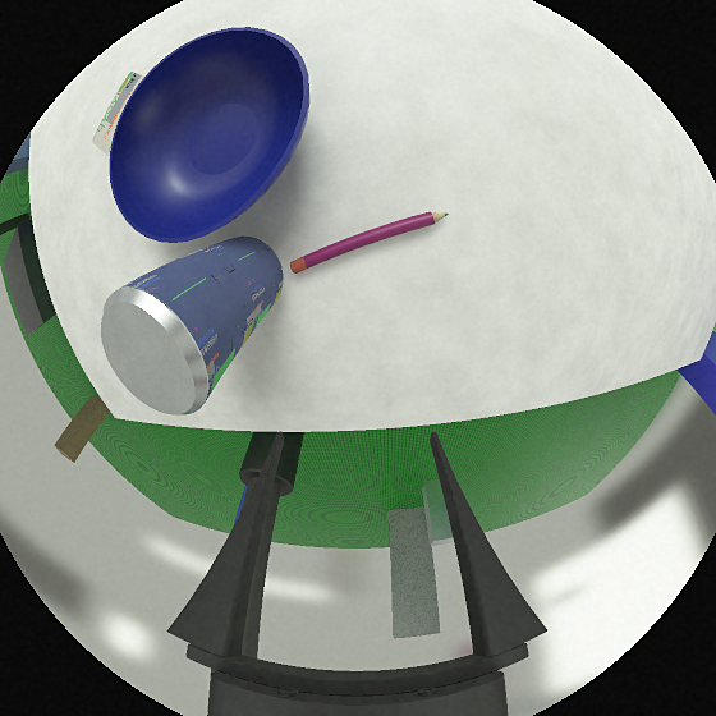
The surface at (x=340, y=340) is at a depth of 8.3 inches.
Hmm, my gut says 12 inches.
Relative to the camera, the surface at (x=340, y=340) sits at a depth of 8.3 inches.
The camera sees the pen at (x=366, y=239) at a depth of 6.1 inches.
